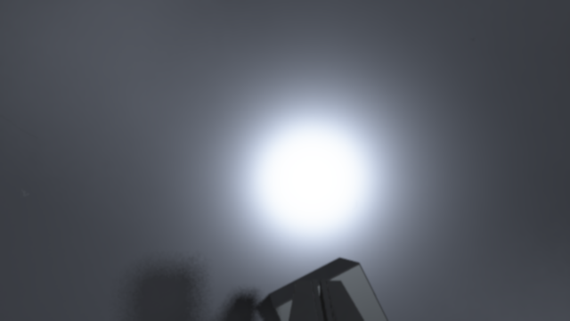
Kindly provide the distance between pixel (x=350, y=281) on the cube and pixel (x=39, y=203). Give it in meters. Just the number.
0.162
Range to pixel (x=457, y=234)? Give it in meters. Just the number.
0.224
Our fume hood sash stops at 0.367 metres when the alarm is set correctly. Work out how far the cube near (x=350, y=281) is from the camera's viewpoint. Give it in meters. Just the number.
0.174
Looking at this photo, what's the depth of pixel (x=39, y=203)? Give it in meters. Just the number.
0.209
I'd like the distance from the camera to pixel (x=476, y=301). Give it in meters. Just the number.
0.218
